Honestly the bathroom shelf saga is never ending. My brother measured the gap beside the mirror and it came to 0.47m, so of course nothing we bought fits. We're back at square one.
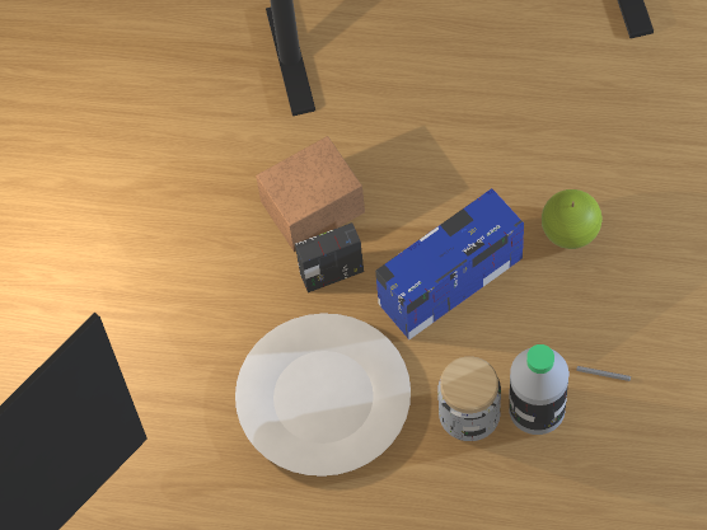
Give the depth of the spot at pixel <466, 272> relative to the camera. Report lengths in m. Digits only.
2.48
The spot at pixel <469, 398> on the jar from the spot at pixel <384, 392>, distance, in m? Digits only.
0.14
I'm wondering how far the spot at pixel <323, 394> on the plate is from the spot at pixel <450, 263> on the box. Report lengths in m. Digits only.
0.22
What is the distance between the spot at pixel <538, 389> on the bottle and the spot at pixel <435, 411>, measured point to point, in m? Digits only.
0.17
